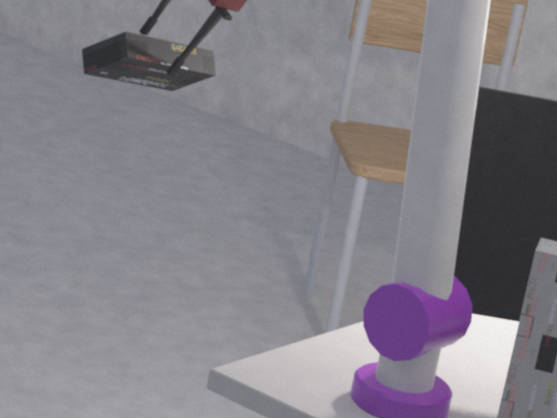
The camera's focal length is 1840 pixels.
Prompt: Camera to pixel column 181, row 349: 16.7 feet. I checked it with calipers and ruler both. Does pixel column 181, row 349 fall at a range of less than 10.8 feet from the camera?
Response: No

